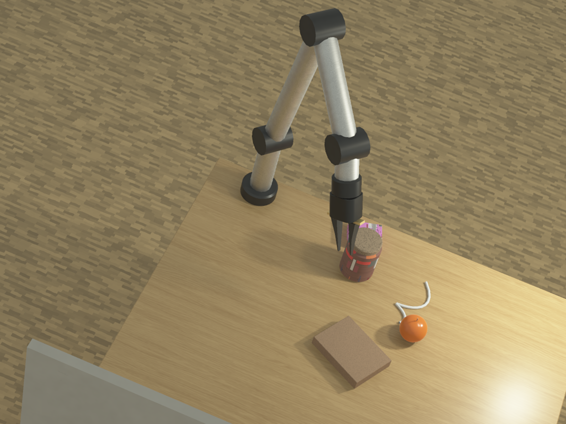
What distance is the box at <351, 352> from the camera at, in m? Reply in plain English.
The depth of the box at <351, 352> is 3.1 metres.
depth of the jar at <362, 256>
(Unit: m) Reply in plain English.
The depth of the jar at <362, 256> is 3.2 metres.
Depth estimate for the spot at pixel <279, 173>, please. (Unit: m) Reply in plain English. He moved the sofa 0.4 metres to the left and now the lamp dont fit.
In camera coordinates, the spot at pixel <279, 173> has a depth of 4.3 metres.
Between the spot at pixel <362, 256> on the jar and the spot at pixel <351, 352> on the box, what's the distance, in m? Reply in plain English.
The distance from the spot at pixel <362, 256> on the jar to the spot at pixel <351, 352> on the box is 0.2 metres.
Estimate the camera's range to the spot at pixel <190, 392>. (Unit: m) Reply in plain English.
The camera sees the spot at pixel <190, 392> at a depth of 3 metres.
